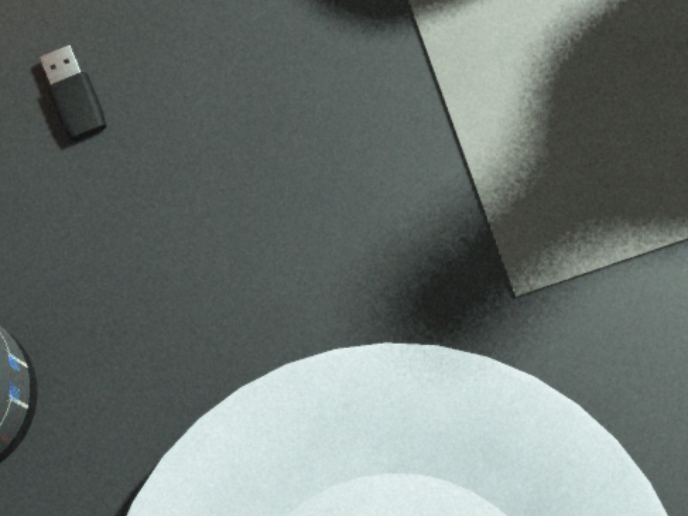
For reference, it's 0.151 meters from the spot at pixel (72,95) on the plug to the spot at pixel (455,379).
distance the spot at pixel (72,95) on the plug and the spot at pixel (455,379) 0.151 meters
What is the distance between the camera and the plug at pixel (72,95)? 0.573 meters
